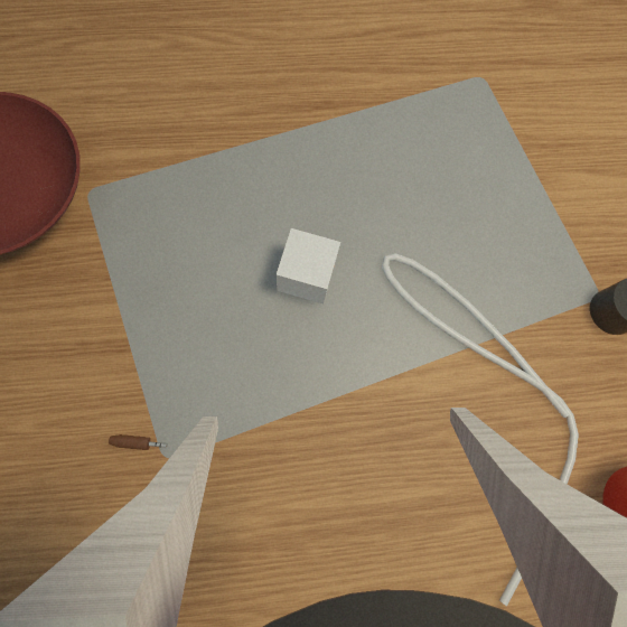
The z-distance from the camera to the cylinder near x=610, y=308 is 16.1 in.
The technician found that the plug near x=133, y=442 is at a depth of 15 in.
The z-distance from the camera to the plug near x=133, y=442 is 15 in.
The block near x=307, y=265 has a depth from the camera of 15.5 in.
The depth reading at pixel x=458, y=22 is 20.3 in.
